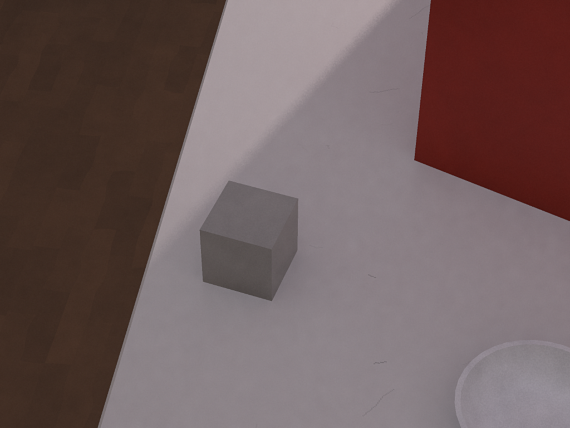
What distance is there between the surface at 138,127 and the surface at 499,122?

136.4 centimetres or so.

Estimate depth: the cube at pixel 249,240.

I'd estimate 67.3 centimetres.

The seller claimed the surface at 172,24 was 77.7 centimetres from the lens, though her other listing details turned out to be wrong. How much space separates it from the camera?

I'd say 224.1 centimetres.

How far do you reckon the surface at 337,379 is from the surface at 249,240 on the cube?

Approximately 8.8 centimetres.

